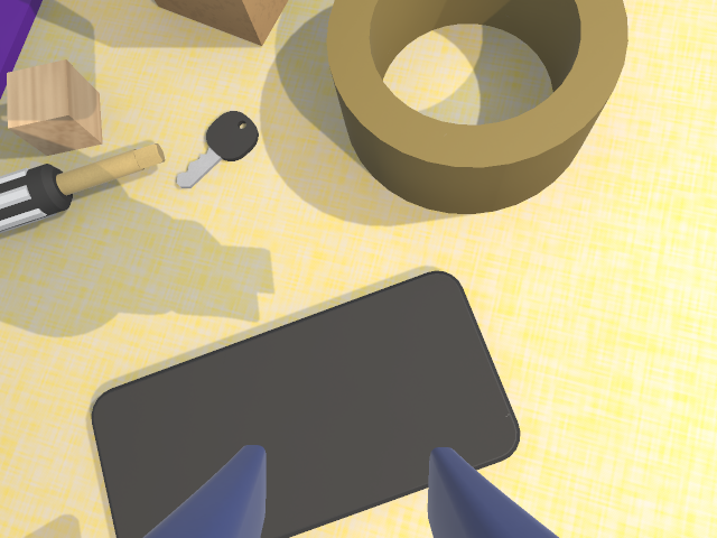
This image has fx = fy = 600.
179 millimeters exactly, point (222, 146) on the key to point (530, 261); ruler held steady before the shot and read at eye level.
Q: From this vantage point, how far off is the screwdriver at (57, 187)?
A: 321 millimeters
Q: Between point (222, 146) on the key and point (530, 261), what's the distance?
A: 179 millimeters
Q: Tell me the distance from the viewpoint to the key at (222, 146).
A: 335 millimeters
